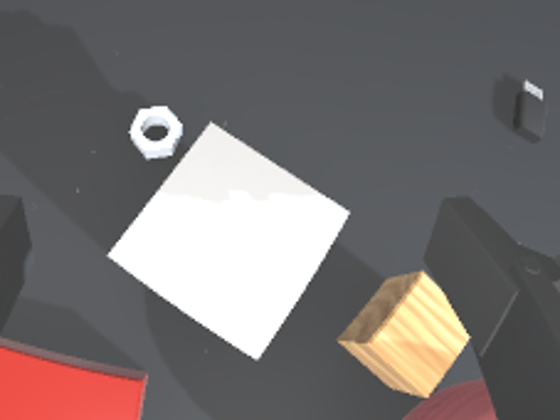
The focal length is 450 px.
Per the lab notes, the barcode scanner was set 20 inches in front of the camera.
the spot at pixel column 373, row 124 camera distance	8 inches
